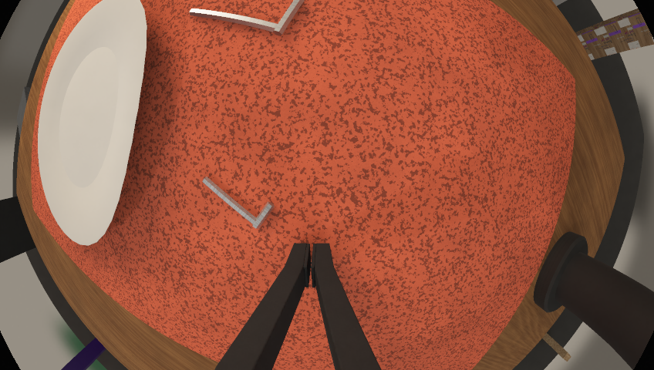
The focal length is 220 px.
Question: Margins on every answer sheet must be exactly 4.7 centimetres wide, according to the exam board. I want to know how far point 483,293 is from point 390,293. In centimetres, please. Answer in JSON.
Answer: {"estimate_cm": 8.7}

